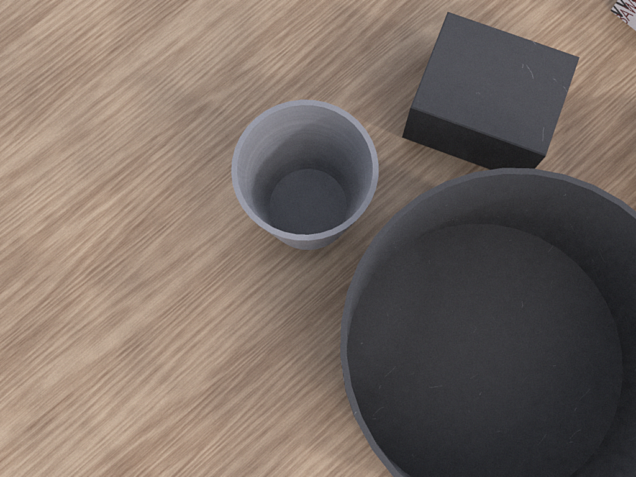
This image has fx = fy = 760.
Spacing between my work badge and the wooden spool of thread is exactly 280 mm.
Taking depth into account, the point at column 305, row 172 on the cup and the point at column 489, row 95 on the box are 118 mm apart.
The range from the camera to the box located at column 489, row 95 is 423 mm.
